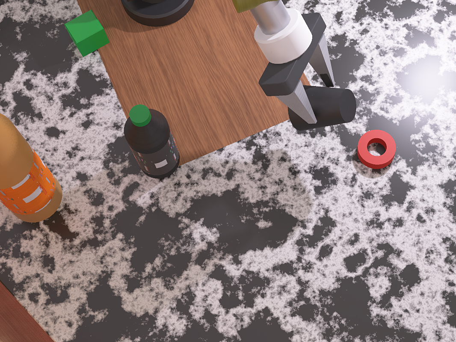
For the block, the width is 0.05 m.
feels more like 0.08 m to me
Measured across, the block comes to 0.05 m.
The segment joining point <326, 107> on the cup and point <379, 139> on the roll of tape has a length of 0.16 m.
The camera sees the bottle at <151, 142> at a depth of 1.26 m.
